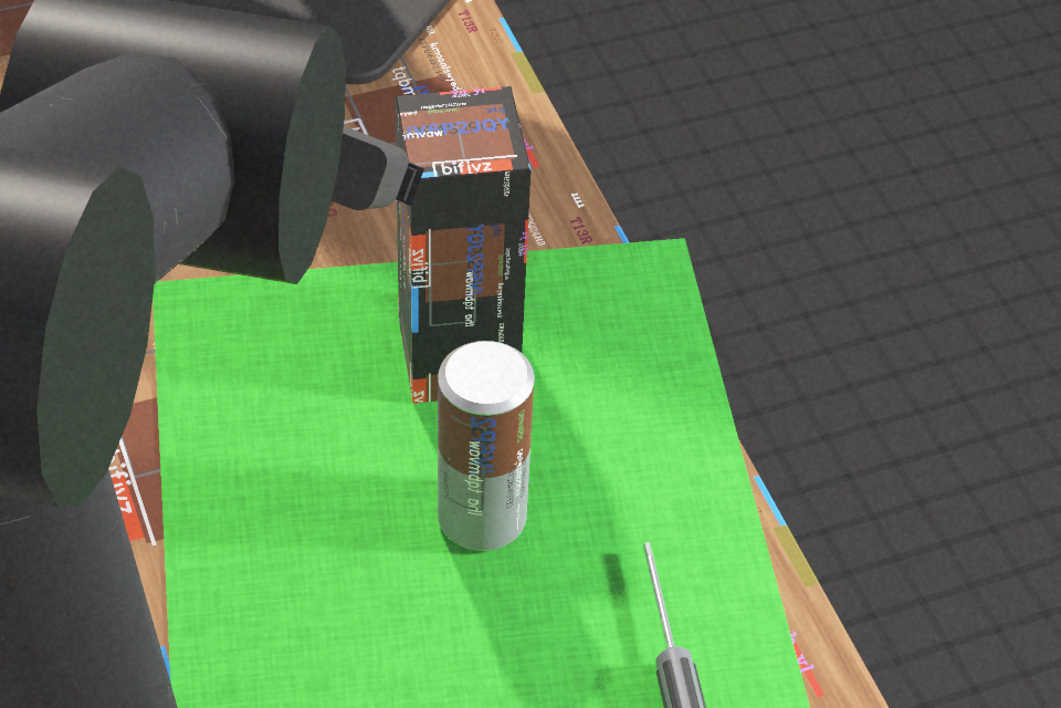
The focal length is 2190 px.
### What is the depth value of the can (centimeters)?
Roughly 121 cm.

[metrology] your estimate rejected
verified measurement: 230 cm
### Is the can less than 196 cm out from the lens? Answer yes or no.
No.

